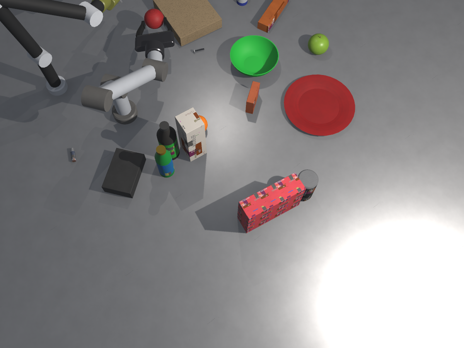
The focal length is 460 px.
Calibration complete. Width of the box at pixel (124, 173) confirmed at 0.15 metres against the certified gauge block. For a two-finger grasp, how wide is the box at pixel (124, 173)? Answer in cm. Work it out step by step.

Actual span = 15.0 cm (as stated)
There's nothing to calculate: the width is 15.0 cm.
